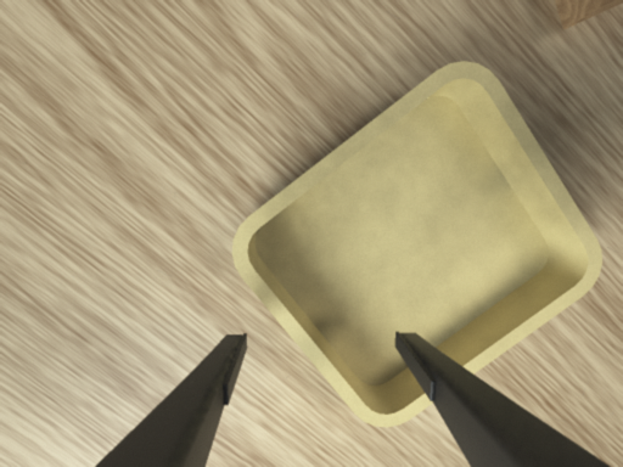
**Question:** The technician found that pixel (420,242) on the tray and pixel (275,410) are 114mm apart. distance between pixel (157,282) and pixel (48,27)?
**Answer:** I get 120mm.

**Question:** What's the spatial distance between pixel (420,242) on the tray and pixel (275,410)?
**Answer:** I'll go with the given 114mm.

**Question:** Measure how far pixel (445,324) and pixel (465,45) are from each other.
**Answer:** I get 132mm.

